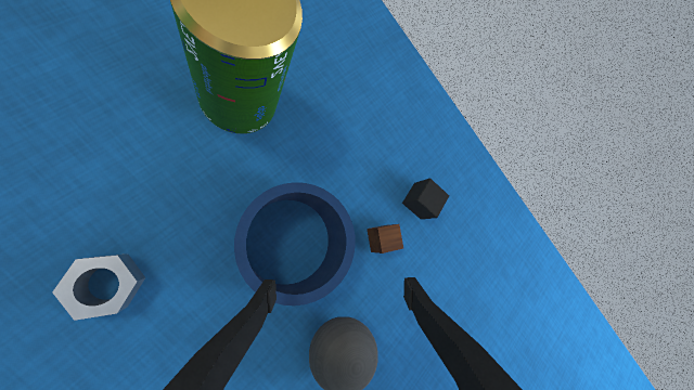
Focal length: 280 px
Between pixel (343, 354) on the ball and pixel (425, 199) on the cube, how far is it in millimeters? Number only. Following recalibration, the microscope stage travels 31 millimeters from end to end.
159

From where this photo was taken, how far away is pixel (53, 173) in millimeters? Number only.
200

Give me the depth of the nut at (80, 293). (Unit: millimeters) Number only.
188

